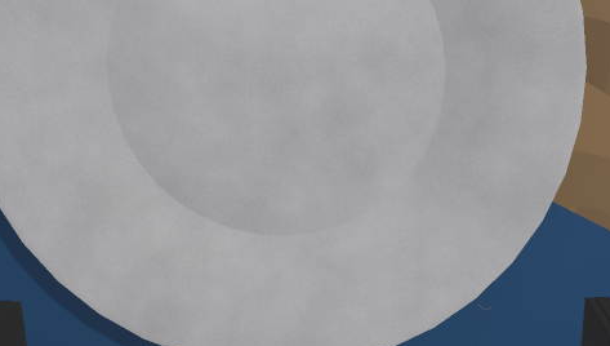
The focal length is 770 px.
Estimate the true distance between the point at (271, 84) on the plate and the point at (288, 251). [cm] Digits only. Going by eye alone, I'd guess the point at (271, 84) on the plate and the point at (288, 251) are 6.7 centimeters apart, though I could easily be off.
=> 7.1
